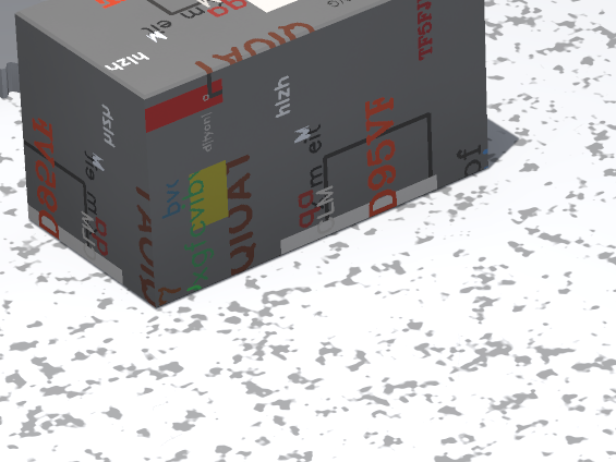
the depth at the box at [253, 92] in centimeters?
174
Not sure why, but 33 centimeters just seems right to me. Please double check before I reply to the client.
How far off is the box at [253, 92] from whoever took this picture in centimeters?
174
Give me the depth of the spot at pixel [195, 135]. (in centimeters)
173
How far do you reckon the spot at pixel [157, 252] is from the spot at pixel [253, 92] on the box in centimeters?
5
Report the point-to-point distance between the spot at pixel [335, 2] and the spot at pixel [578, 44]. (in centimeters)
13
